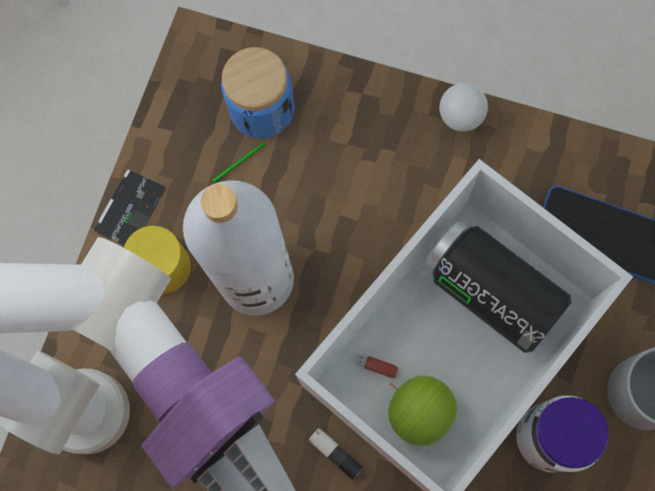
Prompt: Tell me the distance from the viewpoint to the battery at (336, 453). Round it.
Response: Along the camera's viewing axis, the battery at (336, 453) is 101 centimeters out.

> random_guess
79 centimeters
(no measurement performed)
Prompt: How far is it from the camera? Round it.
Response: The z-distance from the camera to the battery at (336, 453) is 101 centimeters.

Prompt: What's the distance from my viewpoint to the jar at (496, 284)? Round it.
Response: The camera depth at the jar at (496, 284) is 95 centimeters.

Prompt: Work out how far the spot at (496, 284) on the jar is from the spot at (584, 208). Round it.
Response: The straight-line distance between the spot at (496, 284) on the jar and the spot at (584, 208) is 20 centimeters.

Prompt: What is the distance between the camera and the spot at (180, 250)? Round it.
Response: The spot at (180, 250) is at a depth of 102 centimeters.

